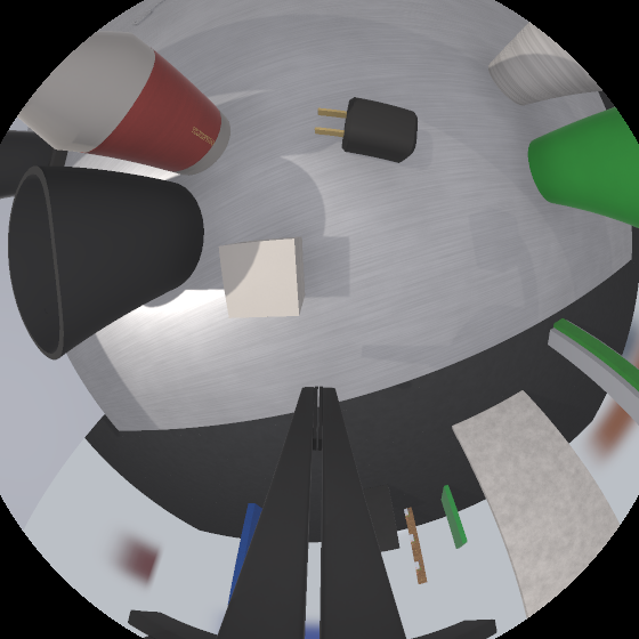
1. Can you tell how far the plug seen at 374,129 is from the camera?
About 77mm.
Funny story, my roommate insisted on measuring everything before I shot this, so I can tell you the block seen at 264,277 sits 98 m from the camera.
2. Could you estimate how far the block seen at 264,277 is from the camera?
Roughly 98mm. The 98 m figure must have the wrong number or unit.
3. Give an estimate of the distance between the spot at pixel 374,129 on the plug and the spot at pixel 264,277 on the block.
About 88mm.
